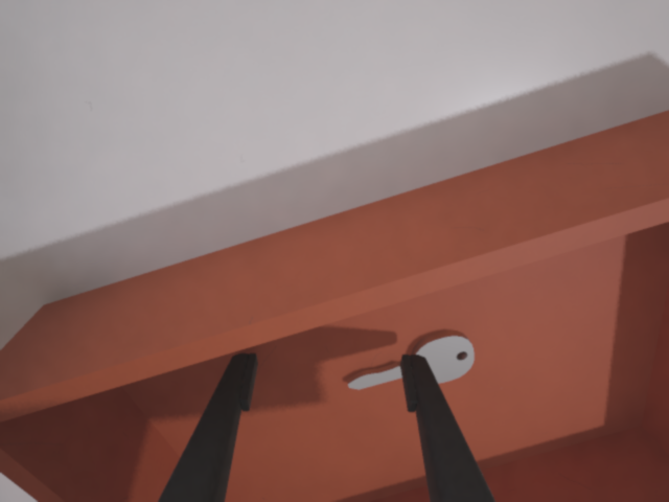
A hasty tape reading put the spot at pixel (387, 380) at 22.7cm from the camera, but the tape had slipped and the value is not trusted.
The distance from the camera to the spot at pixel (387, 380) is 13.1cm.
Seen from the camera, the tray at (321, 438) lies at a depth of 14.7cm.
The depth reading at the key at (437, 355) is 12.8cm.
